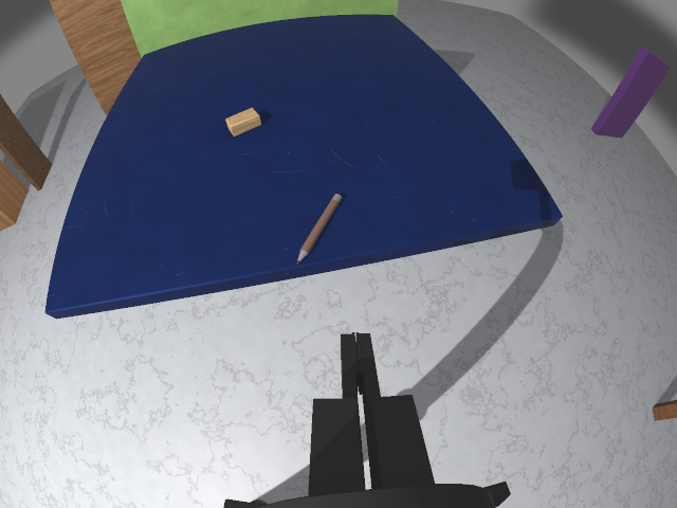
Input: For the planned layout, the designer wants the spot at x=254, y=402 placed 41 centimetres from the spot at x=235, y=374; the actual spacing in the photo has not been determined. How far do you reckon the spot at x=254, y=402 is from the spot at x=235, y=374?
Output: Around 13.5 centimetres.
